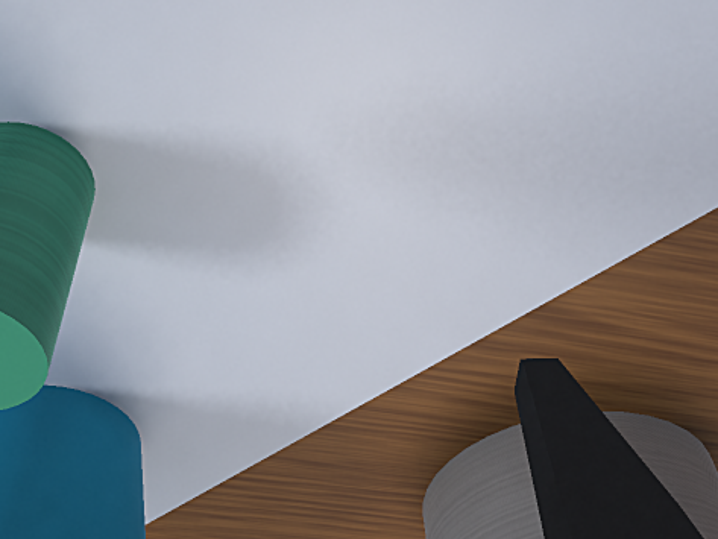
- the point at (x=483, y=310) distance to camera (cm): 26.9
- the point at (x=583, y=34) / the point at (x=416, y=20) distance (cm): 4.1
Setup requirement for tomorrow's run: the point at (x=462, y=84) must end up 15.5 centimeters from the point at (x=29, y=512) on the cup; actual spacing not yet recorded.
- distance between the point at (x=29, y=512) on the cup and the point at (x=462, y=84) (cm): 16.9
